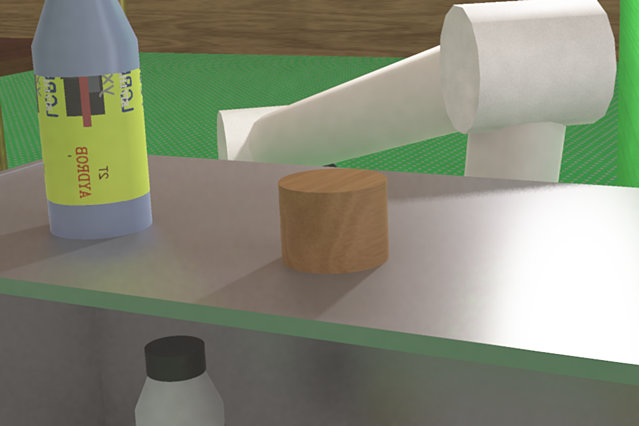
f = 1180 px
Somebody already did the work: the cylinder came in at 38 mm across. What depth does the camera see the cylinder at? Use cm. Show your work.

Actual size = 3.8 cm (from the question)
Endpoints: (280, 222), (387, 219)
Size in the image = sqrt((387 - 280)**2 + (222 - 219)**2) = 107 px
Distance from the camera = focal length * actual size / size in the image = 1180 * 3.8 / 107 = 41.9 cm
